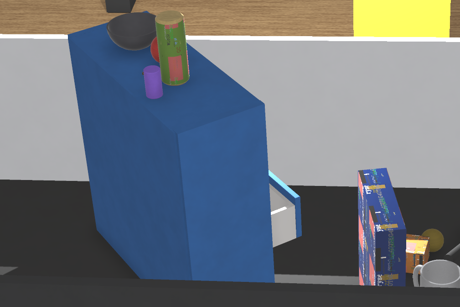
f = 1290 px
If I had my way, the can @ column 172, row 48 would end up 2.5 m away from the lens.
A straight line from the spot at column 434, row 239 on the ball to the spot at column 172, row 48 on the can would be 0.7 m long.
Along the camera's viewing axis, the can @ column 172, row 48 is 2.4 m out.
